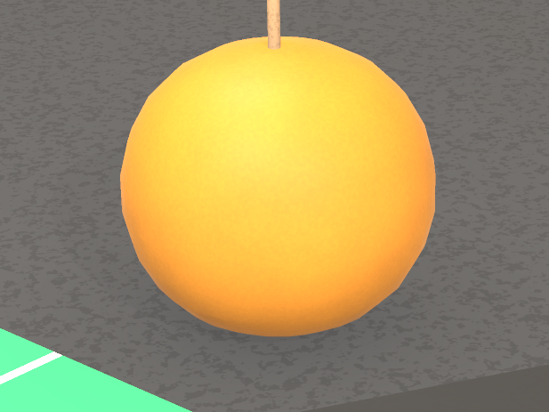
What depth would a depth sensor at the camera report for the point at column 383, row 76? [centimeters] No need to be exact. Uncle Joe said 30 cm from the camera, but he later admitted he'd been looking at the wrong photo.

38 cm

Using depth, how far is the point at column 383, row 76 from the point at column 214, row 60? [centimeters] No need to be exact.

3 cm

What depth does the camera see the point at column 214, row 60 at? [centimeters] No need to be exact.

37 cm

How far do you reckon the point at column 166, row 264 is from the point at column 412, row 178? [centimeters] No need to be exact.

5 cm

